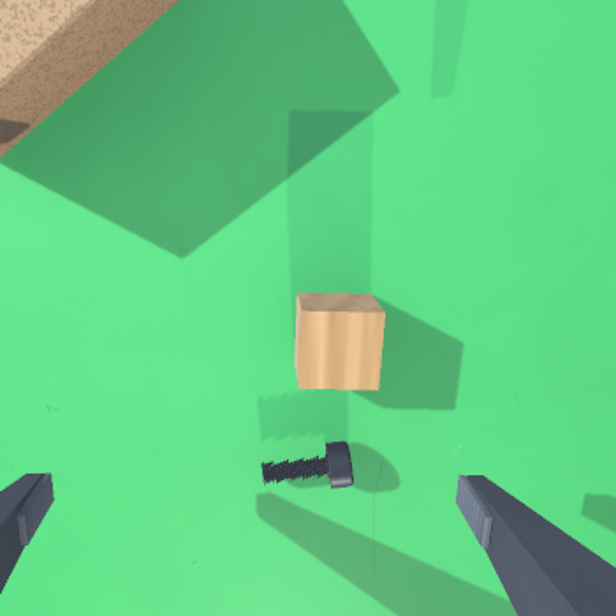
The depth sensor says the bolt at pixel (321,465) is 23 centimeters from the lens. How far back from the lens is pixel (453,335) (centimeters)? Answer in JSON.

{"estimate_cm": 23.2}

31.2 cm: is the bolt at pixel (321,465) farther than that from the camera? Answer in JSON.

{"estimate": false}

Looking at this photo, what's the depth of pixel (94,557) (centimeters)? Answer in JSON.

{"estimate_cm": 24.6}

